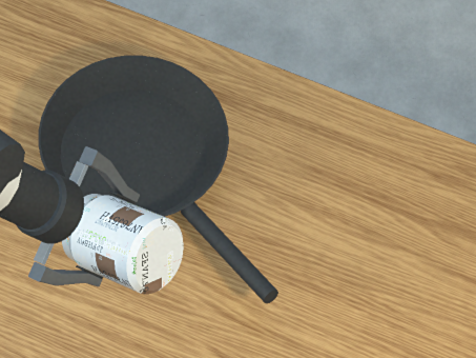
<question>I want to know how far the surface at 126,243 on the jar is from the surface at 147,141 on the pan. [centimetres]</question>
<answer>Just about 52 cm.</answer>
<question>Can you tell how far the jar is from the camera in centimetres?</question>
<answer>Its depth is about 238 cm.</answer>
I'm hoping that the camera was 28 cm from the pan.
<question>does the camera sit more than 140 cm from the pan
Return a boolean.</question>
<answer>True</answer>
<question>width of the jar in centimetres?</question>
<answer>Maybe 11 cm.</answer>
